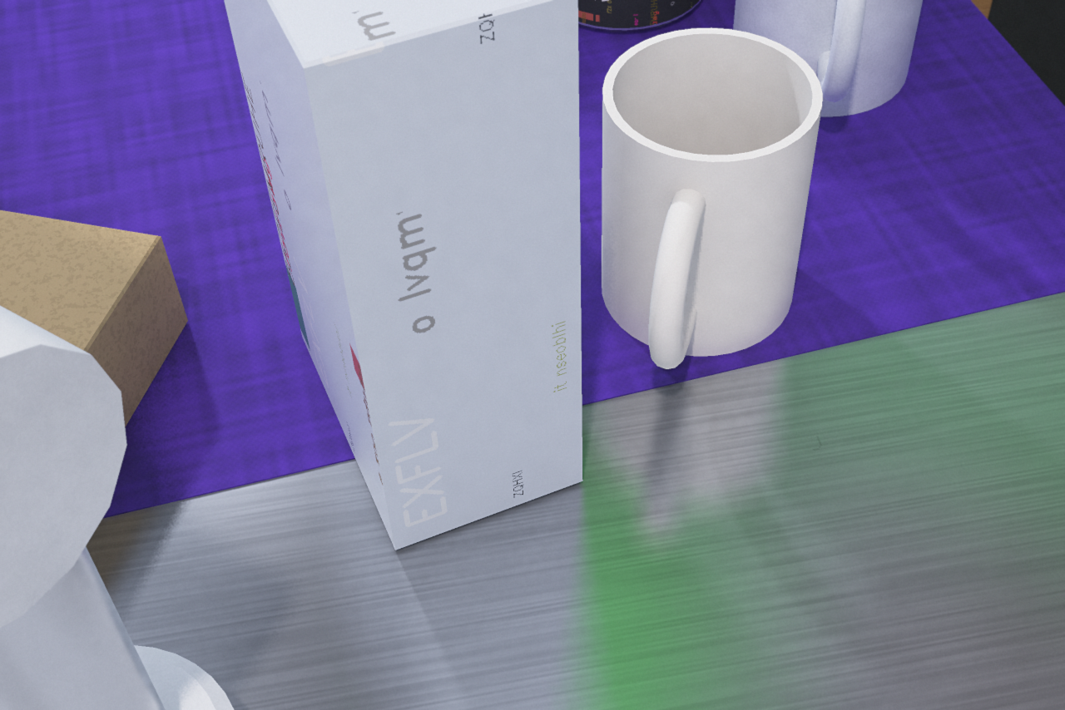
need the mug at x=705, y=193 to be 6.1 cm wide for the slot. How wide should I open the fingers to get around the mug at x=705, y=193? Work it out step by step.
Depth: about 42.7 cm
Edges: (602, 198), (807, 199)
Size in the image = sqrt((807 - 602)^2 + (199 - 198)^2) = 205 px
Focal length: about 1360 px
Real size = depth * size in the image / focal length = 42.7 * 205 / 1360 = 6.4 cm
